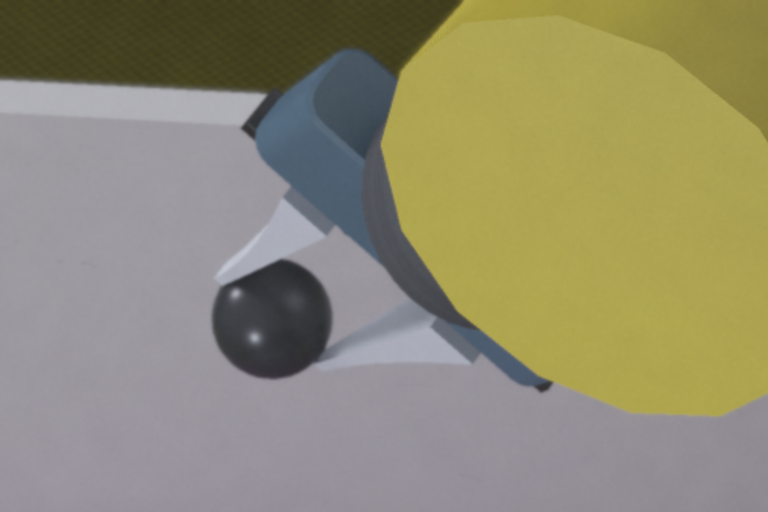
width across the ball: 3.9 cm
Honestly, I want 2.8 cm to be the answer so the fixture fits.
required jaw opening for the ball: 3.9 cm
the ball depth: 79.2 cm
